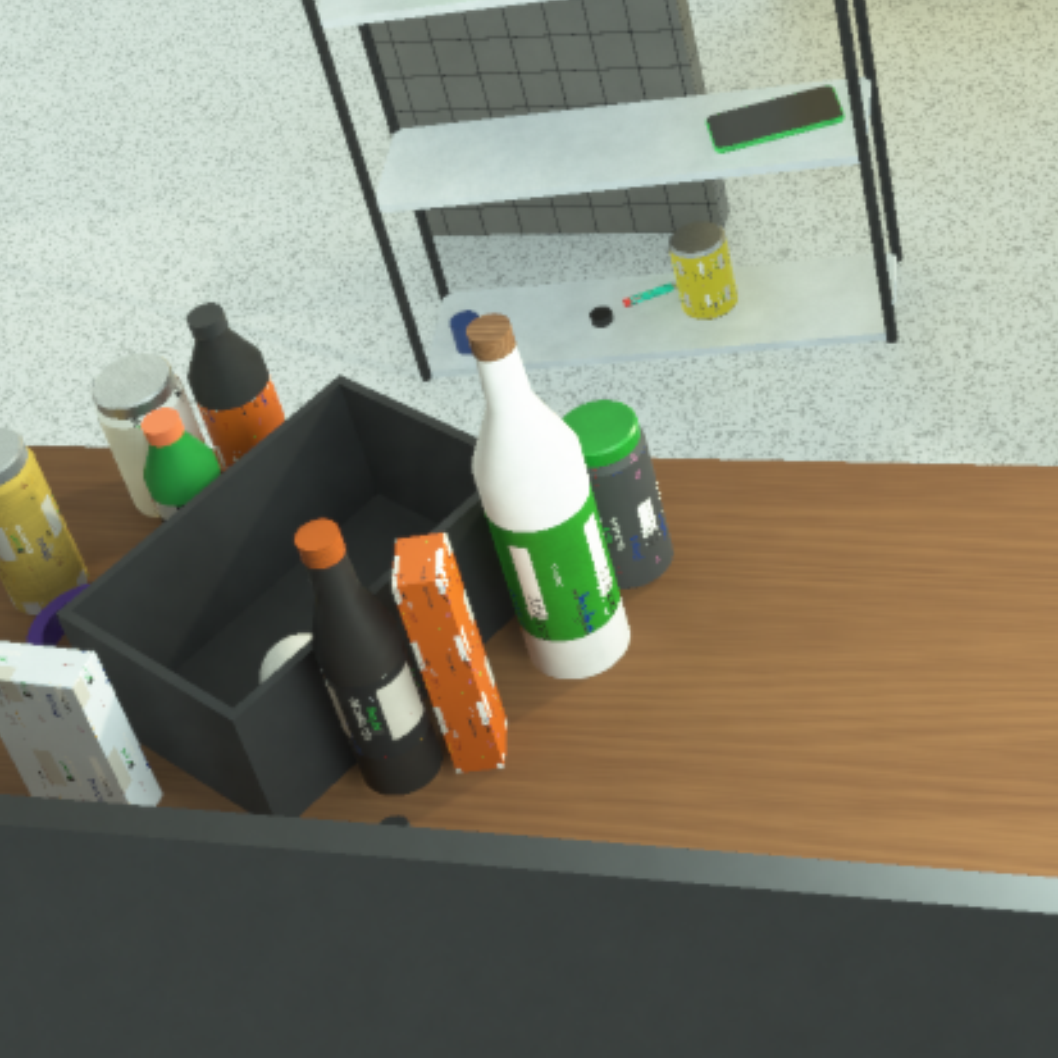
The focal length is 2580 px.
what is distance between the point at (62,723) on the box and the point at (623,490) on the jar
43 cm
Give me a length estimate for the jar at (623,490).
14 cm
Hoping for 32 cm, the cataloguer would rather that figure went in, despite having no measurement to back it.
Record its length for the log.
14 cm
